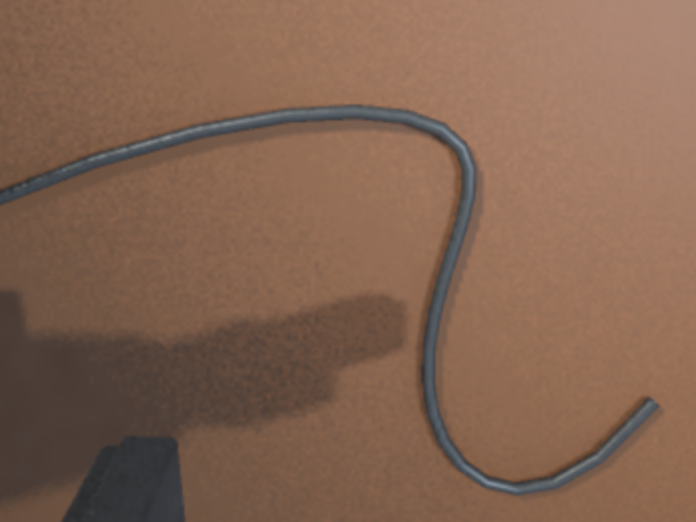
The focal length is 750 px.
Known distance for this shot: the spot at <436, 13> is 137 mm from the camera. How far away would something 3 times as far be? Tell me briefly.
It works out to 411 mm.
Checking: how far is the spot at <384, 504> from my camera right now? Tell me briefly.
177 mm.
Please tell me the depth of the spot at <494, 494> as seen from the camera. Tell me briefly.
The camera is 175 mm from the spot at <494, 494>.
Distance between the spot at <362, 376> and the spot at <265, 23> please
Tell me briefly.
I get 76 mm.
